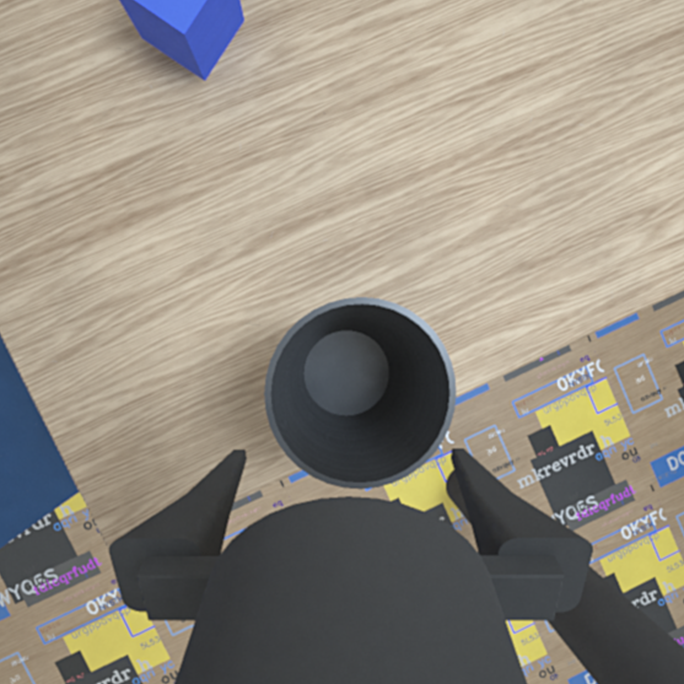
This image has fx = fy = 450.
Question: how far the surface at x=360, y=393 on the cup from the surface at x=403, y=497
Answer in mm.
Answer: 756

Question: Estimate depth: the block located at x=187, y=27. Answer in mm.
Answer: 243

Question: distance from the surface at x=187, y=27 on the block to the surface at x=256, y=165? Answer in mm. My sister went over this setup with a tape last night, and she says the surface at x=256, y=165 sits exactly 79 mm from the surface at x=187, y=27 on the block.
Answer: 79

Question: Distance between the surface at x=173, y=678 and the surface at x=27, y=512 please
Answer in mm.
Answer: 559

